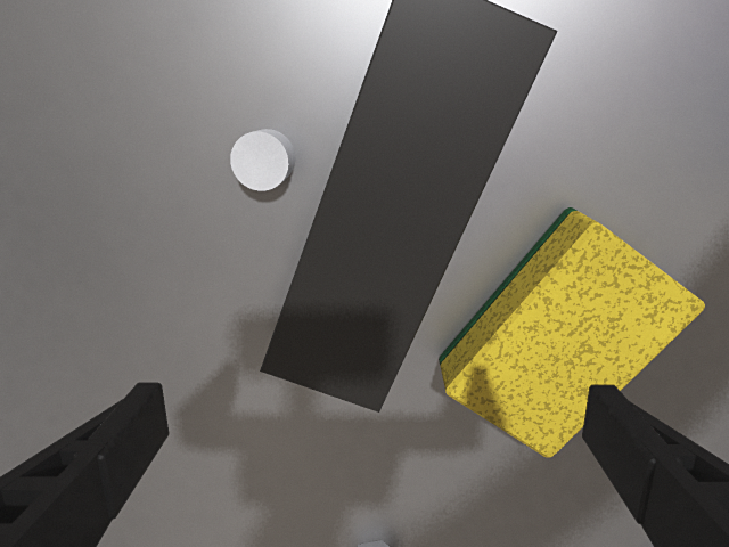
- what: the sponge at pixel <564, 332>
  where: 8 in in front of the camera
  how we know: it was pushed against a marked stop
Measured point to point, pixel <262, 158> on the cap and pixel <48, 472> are 5 in apart.
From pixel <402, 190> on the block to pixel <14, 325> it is 8 in.
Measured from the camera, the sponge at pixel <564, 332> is 8 in away.
